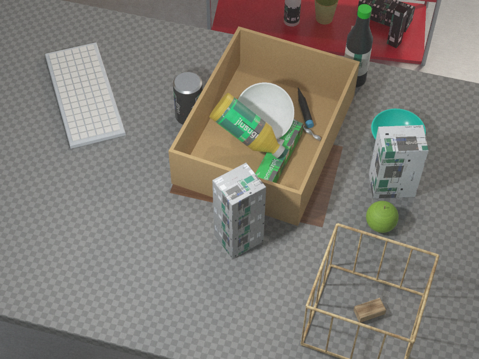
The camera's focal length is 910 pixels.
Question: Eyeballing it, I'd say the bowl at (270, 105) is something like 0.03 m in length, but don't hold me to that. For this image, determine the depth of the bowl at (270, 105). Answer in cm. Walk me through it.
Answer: Actual size ≈ 12.6 cm
Edge pixels: (251, 85), (291, 125)
Size in pixels = √((291 - 251)² + (125 - 85)²) = 57 px
Depth = focal length · actual size / size in pixels = 910 · 12.6 / 57 = 201.2 cm
